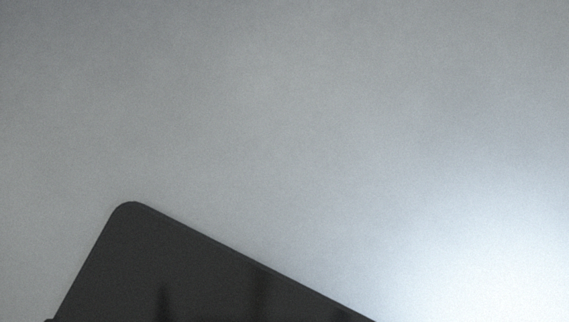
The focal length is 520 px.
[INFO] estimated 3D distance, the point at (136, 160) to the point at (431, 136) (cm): 14.1
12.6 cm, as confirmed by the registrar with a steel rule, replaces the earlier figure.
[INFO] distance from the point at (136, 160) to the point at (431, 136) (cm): 12.6
